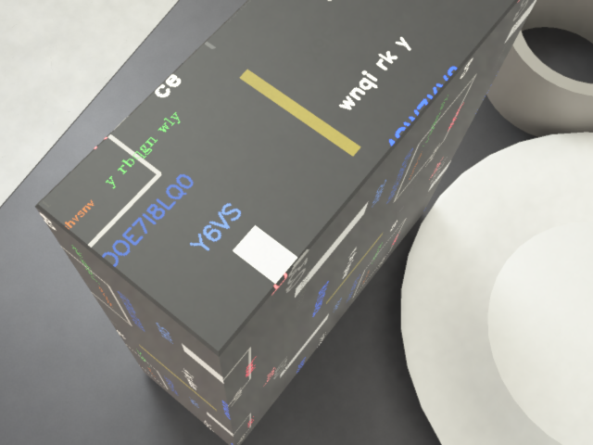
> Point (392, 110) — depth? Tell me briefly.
Close to 7.7 inches.
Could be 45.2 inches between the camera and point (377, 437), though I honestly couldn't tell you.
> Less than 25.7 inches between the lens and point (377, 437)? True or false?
True
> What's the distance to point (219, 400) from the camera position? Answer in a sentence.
The camera is 9.3 inches from point (219, 400).
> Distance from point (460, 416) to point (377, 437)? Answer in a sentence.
My estimate is 1.6 inches.
